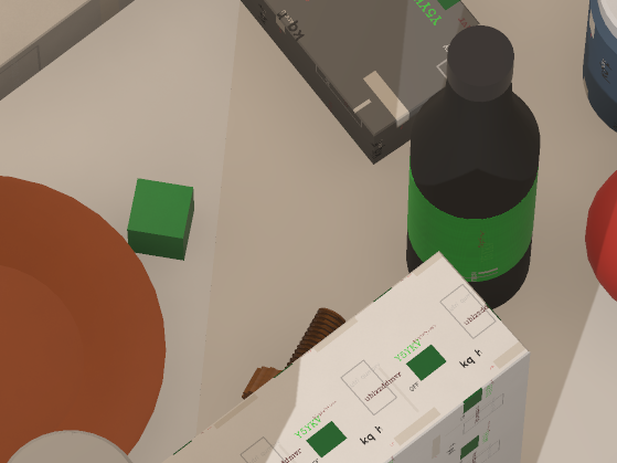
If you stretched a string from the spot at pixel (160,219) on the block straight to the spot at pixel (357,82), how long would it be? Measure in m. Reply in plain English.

The straight-line distance between the spot at pixel (160,219) on the block and the spot at pixel (357,82) is 0.12 metres.

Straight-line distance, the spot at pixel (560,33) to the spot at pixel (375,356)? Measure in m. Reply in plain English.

Measured point to point, the spot at pixel (560,33) and the spot at pixel (375,356) are 0.35 metres apart.

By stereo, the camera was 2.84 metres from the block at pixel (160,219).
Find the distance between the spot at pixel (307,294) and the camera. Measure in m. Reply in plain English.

The range from the camera to the spot at pixel (307,294) is 2.85 metres.

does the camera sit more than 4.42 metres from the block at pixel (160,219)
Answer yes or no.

no

